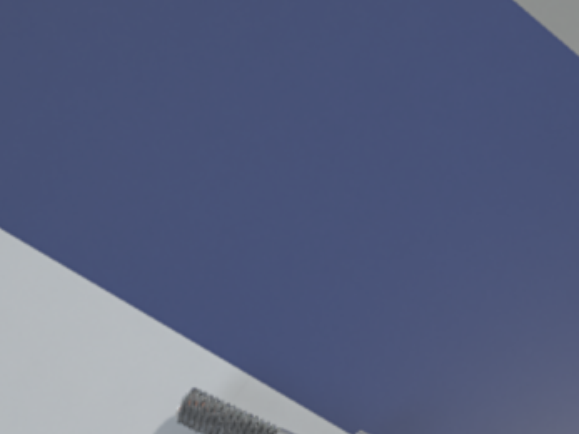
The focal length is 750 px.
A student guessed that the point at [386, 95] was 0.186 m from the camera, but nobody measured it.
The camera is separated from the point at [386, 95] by 0.22 m.
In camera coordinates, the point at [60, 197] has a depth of 0.195 m.
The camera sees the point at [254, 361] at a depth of 0.165 m.
